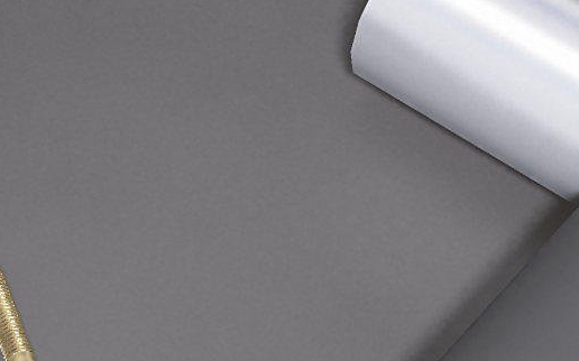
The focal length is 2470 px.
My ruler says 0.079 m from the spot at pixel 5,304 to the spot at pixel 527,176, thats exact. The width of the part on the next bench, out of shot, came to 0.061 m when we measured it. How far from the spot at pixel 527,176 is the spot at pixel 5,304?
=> 0.079 m.
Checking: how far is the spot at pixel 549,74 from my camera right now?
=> Around 0.353 m.
